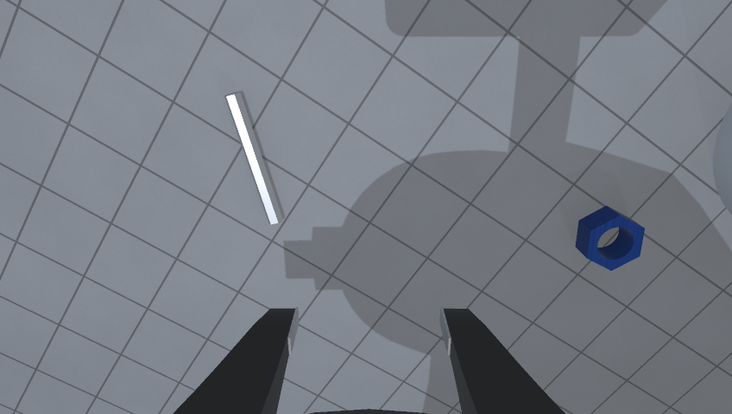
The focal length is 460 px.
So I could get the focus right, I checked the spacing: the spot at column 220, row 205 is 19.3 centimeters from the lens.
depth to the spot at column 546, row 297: 21 centimeters.
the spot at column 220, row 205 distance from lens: 19.3 centimeters.
